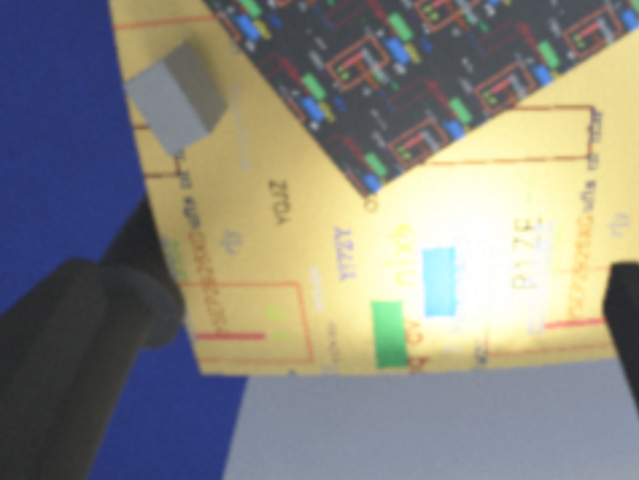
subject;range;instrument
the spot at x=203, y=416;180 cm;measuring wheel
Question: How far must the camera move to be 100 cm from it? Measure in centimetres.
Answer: 80 cm

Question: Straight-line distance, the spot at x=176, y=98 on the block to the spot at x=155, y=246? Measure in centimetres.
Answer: About 18.1 cm

